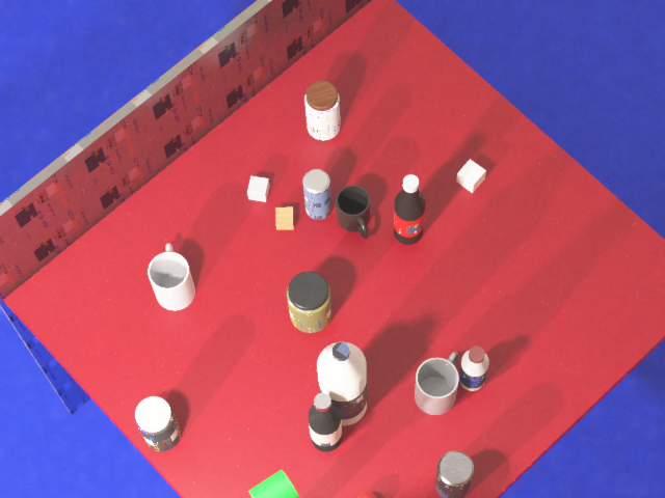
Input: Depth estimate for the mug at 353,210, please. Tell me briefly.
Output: Roughly 3 m.
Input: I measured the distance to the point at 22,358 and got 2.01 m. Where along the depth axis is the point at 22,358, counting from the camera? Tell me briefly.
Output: According to the information above, 2.01 m.
